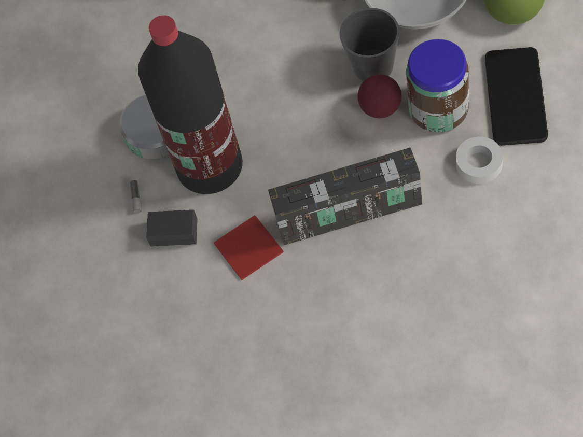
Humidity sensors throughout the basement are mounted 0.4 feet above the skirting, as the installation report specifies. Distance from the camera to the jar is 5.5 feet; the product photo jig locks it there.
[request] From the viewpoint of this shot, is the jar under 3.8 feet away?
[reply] no
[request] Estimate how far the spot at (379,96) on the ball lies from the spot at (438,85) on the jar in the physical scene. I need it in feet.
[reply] 0.3
